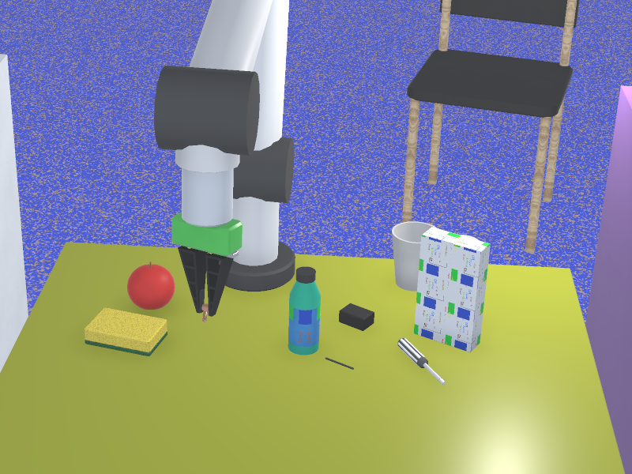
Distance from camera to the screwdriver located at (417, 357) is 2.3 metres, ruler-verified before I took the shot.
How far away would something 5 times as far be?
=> 11.5 metres.
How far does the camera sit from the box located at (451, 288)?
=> About 2.32 metres.
